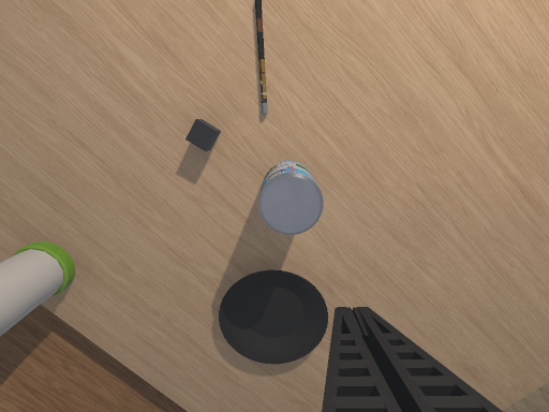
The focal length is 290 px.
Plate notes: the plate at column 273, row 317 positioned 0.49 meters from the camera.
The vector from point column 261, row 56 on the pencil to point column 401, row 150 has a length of 0.23 meters.
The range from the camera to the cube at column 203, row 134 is 0.38 meters.
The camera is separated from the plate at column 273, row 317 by 0.49 meters.
